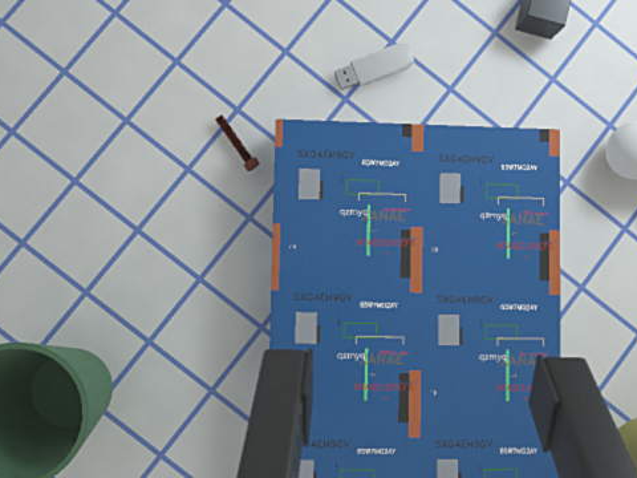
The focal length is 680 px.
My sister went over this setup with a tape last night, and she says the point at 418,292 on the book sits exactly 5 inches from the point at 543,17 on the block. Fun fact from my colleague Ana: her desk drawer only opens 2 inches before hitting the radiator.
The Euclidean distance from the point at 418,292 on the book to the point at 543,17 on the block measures 5 inches.
